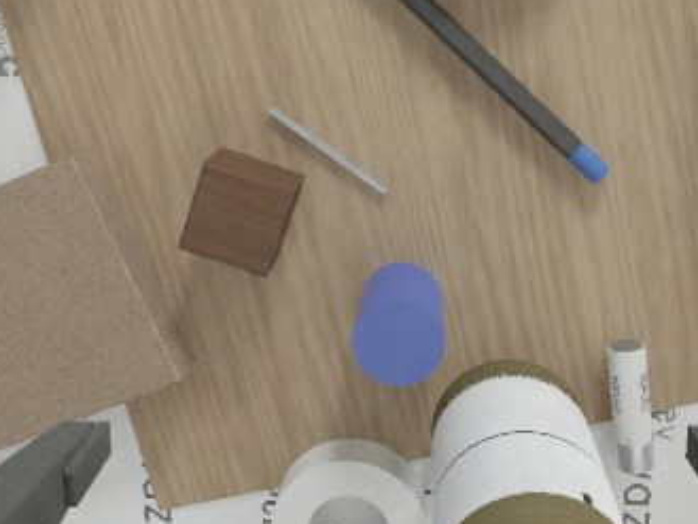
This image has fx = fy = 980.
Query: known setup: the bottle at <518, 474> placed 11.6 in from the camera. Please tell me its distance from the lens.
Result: 11.6 in
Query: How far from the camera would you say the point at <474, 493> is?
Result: 11.6 in
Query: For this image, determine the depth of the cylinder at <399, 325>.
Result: 13.2 in
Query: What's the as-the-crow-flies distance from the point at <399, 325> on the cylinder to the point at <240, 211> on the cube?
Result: 2.7 in
